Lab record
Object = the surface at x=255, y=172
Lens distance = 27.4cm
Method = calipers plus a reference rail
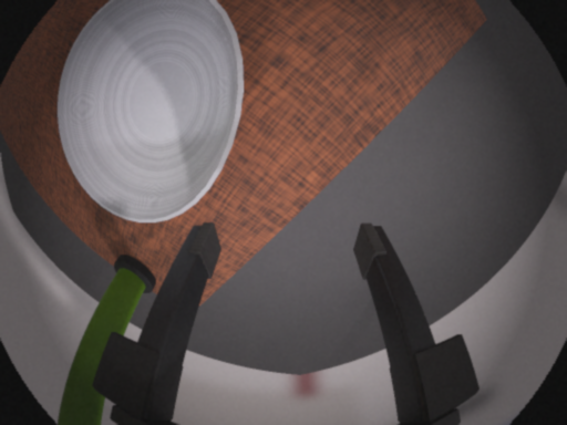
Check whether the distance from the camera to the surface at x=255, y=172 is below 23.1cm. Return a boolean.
False
